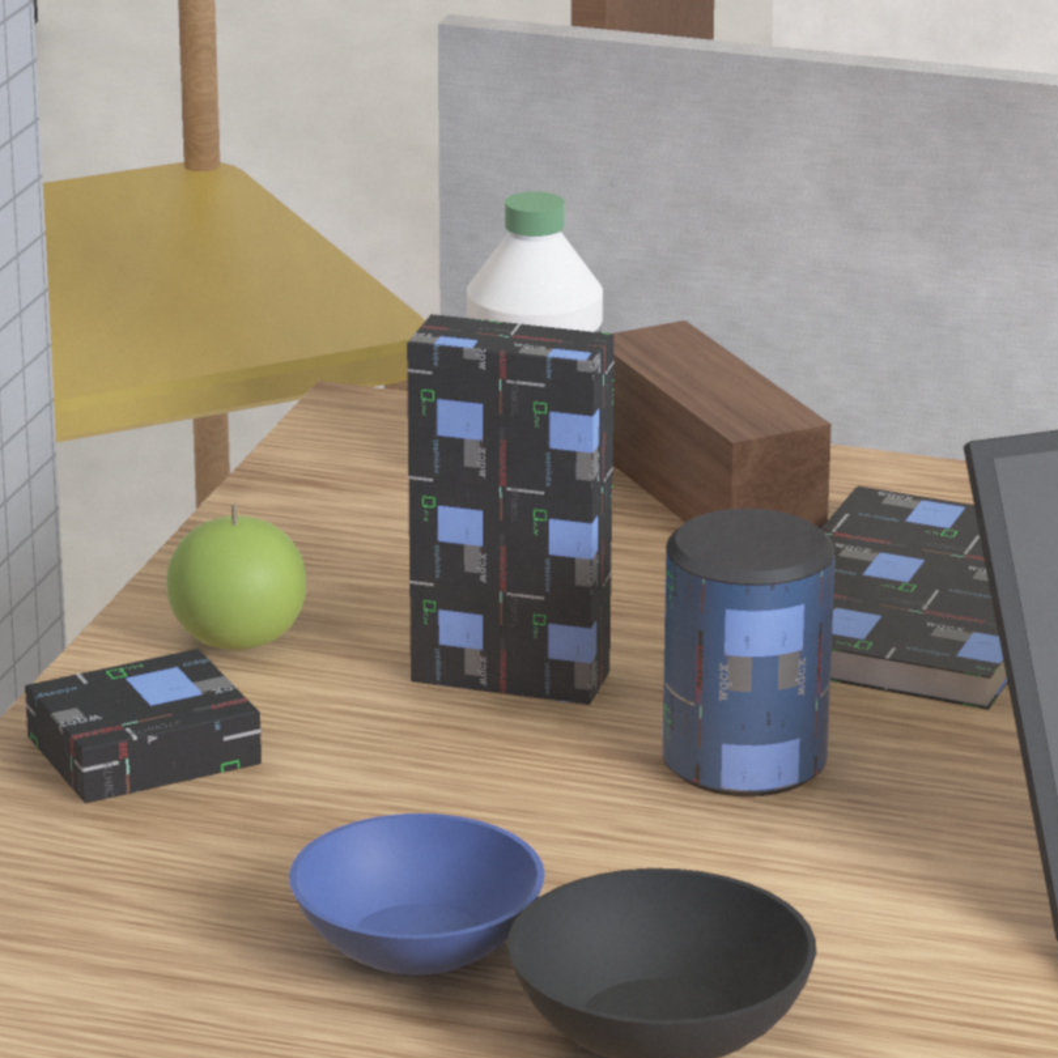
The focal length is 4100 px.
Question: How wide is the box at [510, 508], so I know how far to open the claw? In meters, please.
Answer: 0.09 metres

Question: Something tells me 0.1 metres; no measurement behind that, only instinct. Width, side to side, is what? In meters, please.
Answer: 0.09 metres

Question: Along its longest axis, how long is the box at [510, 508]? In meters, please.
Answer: 0.18 metres

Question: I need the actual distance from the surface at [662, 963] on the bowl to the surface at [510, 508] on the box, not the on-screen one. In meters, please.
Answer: 0.28 metres

